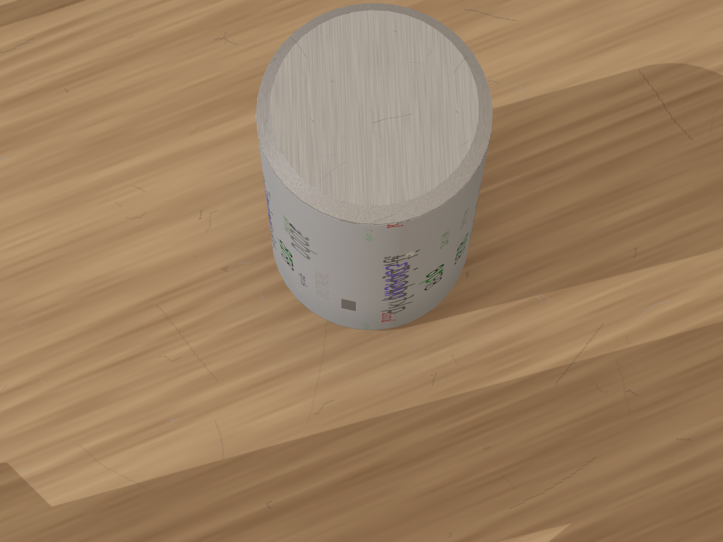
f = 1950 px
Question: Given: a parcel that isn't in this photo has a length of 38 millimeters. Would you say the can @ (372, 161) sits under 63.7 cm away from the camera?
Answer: Yep

